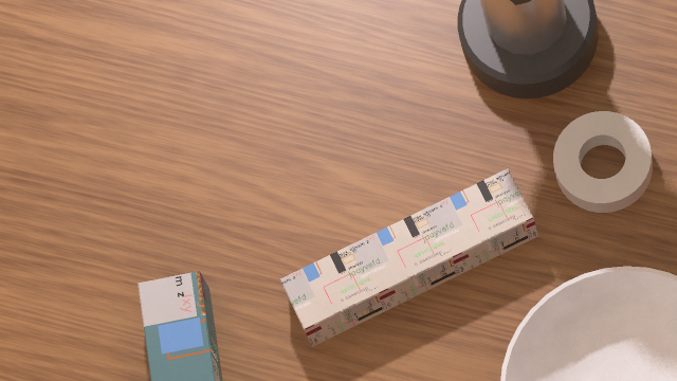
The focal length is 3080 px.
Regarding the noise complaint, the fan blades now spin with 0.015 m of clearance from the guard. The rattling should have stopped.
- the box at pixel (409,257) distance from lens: 2.06 m
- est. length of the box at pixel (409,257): 0.17 m
